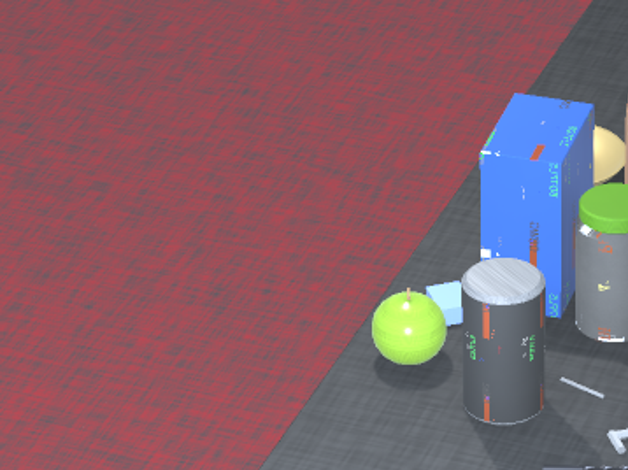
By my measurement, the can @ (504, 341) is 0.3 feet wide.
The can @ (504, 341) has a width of 0.3 feet.
